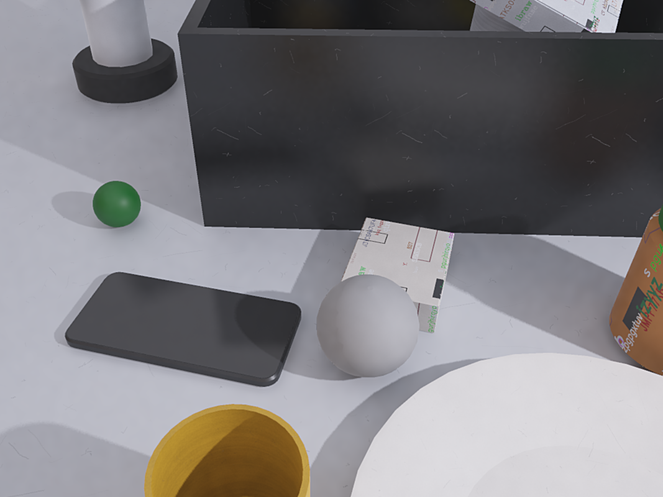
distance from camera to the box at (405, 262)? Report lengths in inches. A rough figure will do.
19 inches
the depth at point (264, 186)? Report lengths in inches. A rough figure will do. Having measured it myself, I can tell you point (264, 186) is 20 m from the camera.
That 20 m doesn't fit this picture. I'd estimate 20 inches.
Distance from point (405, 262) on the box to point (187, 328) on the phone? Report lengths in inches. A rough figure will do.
6 inches
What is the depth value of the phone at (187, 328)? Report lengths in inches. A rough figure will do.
18 inches
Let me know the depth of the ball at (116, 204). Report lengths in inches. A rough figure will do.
20 inches
